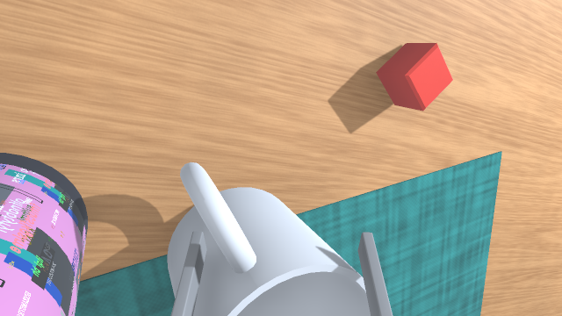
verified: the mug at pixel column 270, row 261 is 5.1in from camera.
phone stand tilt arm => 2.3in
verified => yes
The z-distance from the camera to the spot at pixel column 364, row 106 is 8.6in.
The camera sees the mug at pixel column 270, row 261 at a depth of 5.1in.
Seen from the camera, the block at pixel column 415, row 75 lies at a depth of 7.6in.
